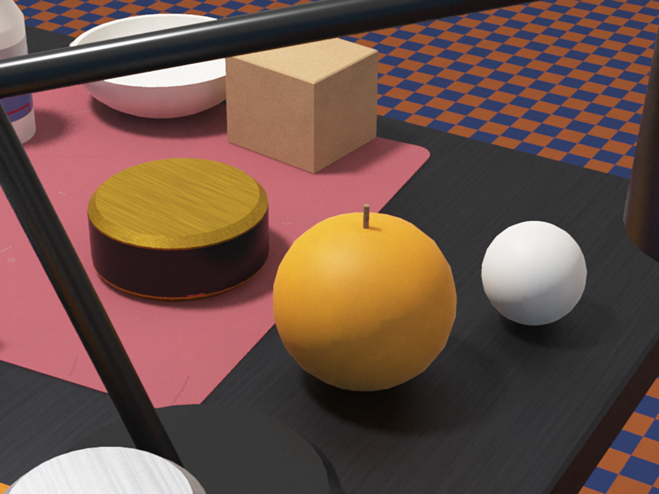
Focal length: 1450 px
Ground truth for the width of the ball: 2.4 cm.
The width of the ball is 2.4 cm.
